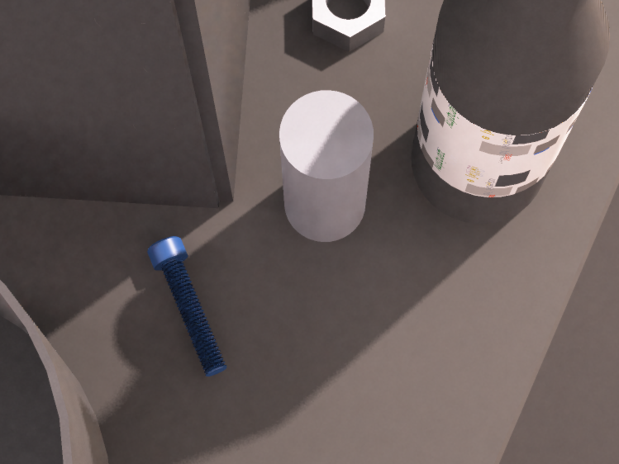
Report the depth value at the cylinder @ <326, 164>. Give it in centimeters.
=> I'd say 52.4 centimeters.
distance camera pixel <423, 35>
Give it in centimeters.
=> It's 63.5 centimeters away.
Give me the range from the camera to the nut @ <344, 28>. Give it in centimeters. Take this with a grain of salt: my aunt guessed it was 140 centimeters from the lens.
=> 61.7 centimeters from the camera.
